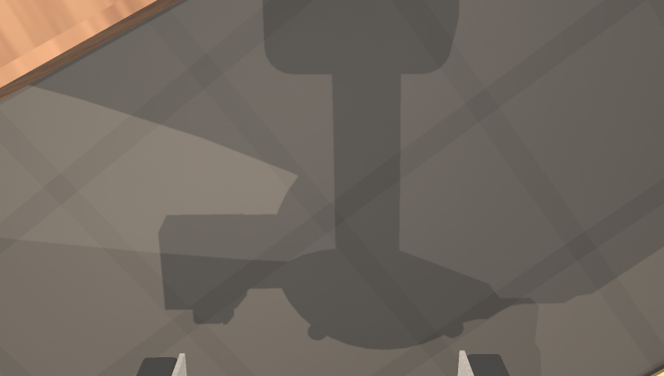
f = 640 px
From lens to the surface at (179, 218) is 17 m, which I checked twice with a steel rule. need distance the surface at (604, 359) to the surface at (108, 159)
About 15.2 cm.
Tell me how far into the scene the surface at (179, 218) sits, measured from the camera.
It looks closer to 17.2 cm, so I'd double-check that 17 m.
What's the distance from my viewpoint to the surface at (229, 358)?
About 18.6 cm.
